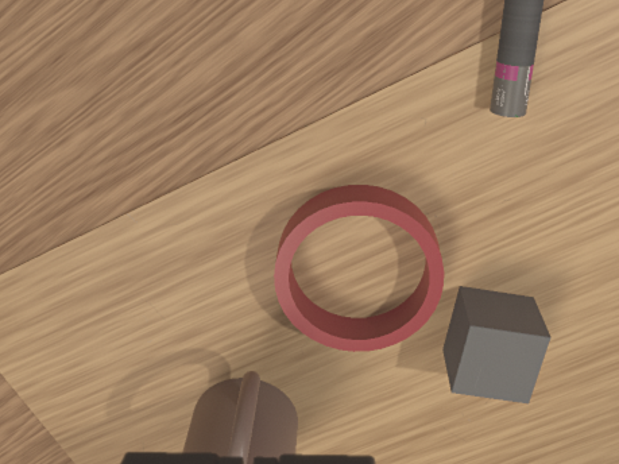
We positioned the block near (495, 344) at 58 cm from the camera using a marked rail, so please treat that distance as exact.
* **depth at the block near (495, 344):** 58 cm
